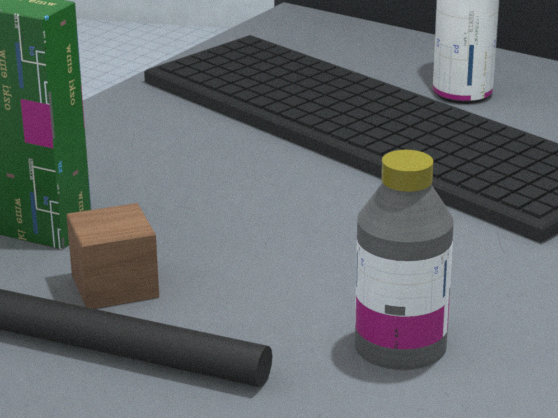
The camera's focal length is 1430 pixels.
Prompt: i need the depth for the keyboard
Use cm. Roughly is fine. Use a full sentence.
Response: Relative to the camera, the keyboard sits at a depth of 117 centimetres.

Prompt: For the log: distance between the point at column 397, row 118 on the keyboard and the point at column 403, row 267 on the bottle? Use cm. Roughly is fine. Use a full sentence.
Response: The Euclidean distance from the point at column 397, row 118 on the keyboard to the point at column 403, row 267 on the bottle measures 36 centimetres.

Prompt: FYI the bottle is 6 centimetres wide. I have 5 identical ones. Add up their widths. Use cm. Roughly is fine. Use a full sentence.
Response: That comes to 30 centimetres.

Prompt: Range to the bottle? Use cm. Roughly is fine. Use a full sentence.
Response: The scene depth at the bottle is 89 centimetres.

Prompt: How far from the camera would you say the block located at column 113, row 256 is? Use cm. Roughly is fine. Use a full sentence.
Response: The camera is separated from the block located at column 113, row 256 by 97 centimetres.

